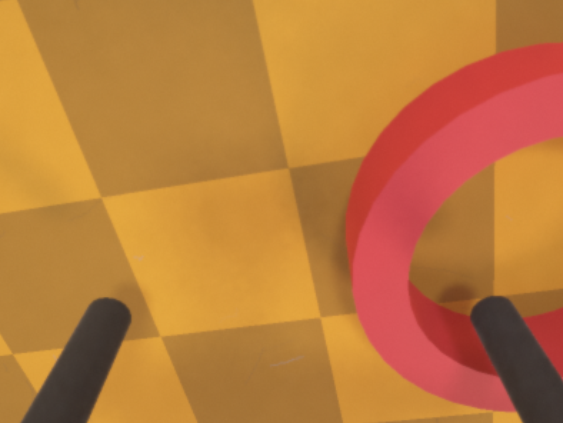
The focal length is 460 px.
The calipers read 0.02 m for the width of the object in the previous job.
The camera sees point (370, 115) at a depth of 0.121 m.
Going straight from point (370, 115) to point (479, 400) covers 0.091 m.
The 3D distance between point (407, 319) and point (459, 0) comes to 0.082 m.
